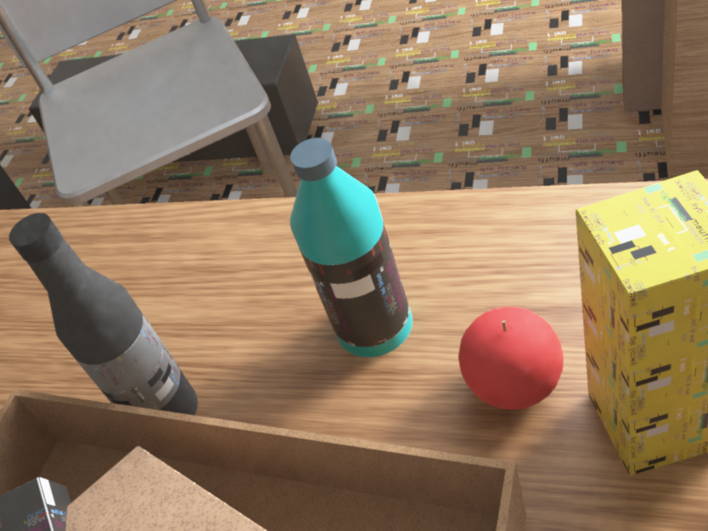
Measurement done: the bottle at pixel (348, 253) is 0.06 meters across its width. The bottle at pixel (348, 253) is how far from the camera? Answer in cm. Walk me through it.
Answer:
Real span ≈ 6.0 cm (as stated)
Edges: (306, 263), (386, 230)
Span in the image = √((386 - 306)² + (263 - 230)²) = 87 px
Focal length ≈ 820 px
Distance from the camera = focal length × real span / span in the image = 820 × 6.0 / 87 = 56.6 cm
